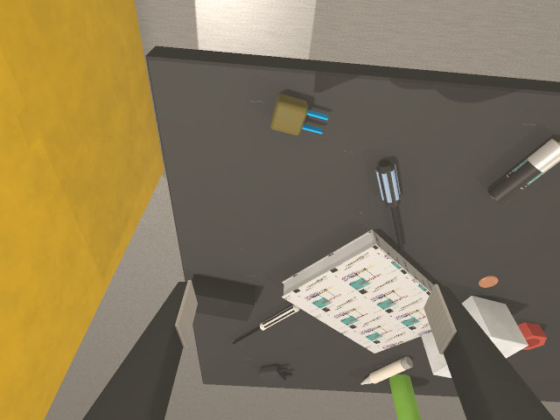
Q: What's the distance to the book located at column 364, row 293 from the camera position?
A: 40.5 cm.
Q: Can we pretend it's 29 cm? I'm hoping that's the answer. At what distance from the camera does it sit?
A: 40.5 cm.
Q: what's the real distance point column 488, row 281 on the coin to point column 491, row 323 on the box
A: 5.1 cm.
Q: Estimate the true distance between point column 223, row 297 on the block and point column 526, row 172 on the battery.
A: 33.7 cm.
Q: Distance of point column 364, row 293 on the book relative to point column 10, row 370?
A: 53.2 cm.
